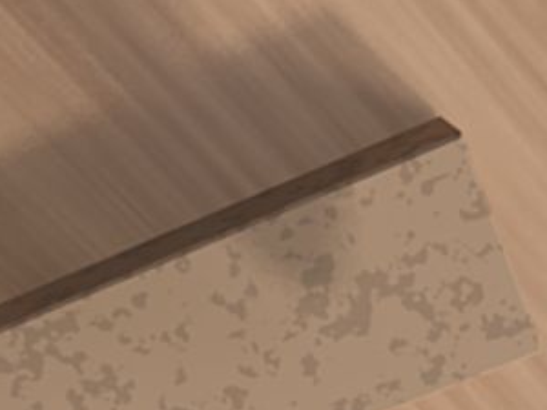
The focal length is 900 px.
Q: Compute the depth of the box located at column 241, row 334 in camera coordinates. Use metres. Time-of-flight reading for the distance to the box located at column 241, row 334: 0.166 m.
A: The camera is 0.166 m from the box located at column 241, row 334.
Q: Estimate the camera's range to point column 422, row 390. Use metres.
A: 0.17 m from the camera.
